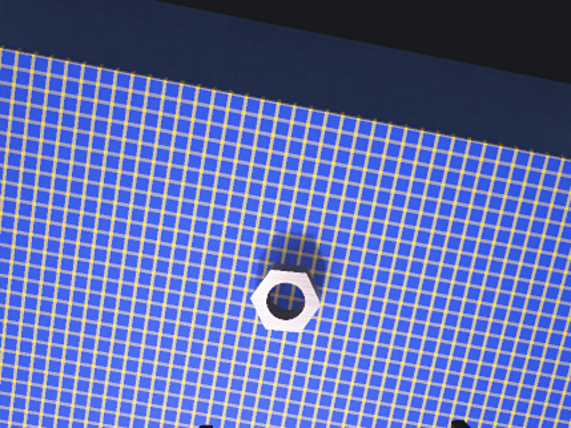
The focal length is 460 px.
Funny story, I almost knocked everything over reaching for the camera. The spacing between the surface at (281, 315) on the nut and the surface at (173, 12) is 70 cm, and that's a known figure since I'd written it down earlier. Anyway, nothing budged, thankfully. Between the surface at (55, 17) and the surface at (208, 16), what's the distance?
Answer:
I get 25.2 cm.
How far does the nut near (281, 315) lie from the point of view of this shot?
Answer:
21.7 cm from the camera.
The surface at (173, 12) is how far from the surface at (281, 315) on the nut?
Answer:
It comes to 70 cm.
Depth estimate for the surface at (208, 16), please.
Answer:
77.3 cm from the camera.
